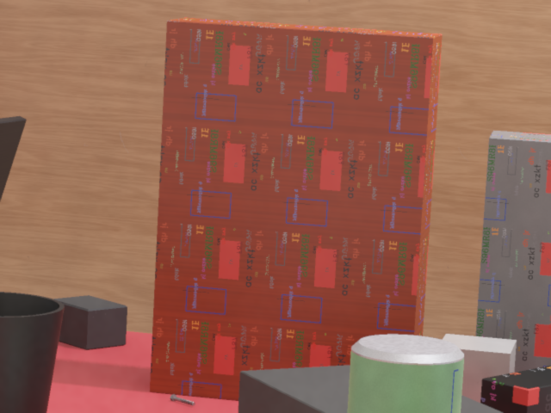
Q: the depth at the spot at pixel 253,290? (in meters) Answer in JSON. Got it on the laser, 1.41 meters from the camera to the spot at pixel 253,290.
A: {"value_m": 1.41}
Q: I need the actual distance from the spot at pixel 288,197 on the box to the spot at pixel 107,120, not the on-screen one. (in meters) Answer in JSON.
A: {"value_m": 0.47}
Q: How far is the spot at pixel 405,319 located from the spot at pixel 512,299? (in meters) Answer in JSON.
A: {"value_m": 0.1}
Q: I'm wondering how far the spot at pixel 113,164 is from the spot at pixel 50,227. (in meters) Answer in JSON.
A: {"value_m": 0.08}
